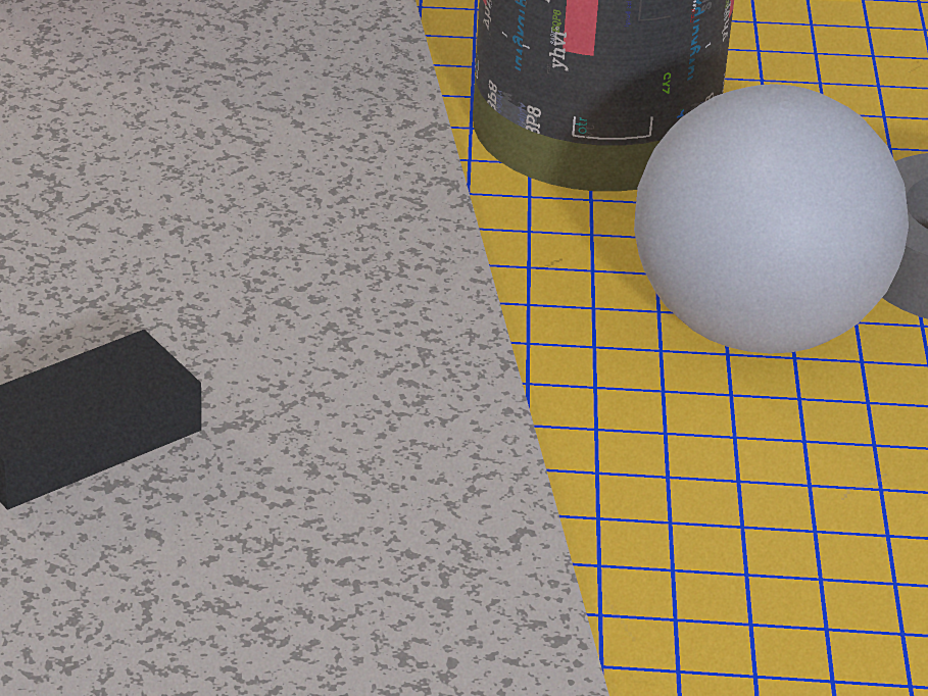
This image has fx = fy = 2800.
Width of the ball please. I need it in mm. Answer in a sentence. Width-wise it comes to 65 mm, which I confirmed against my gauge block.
It's 65 mm.
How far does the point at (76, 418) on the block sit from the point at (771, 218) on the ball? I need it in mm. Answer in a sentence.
It comes to 171 mm.
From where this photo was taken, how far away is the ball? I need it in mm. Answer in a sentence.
It's 661 mm away.
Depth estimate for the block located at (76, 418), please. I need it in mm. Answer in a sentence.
That's 657 mm.
